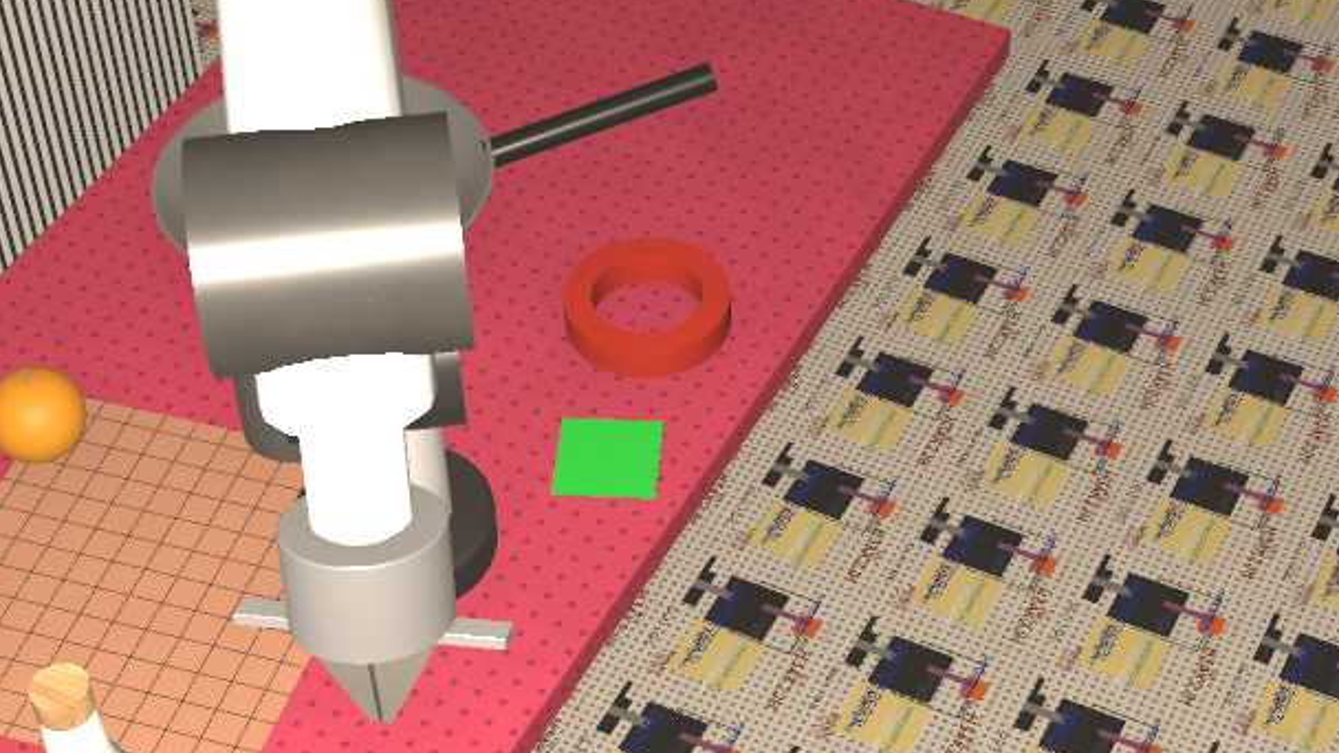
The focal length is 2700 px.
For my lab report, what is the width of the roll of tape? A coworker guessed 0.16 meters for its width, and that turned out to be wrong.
around 0.11 meters

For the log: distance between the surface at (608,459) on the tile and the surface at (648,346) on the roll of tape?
around 0.09 meters

